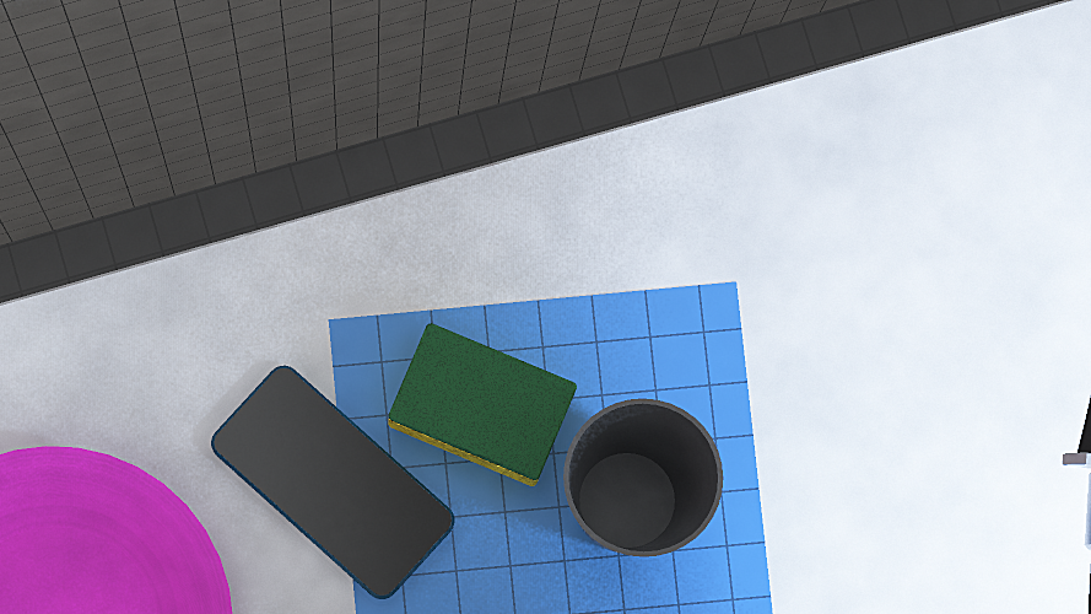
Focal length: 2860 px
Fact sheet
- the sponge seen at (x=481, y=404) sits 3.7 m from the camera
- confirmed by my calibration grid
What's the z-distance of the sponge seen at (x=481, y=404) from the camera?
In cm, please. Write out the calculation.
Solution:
Depth ≈ 370.0 cm (your figure)
Answer: 370.0 cm
